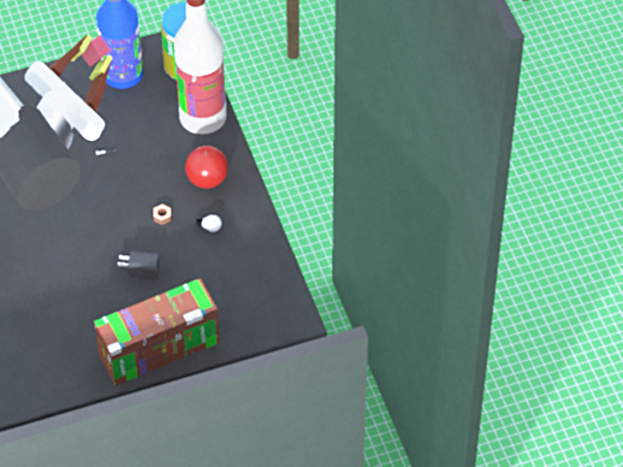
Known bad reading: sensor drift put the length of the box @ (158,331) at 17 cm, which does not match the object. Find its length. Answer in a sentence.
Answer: The span of the box @ (158,331) along its longest direction is 19 cm.
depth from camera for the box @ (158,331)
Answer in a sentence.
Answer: The range from the camera to the box @ (158,331) is 334 cm.
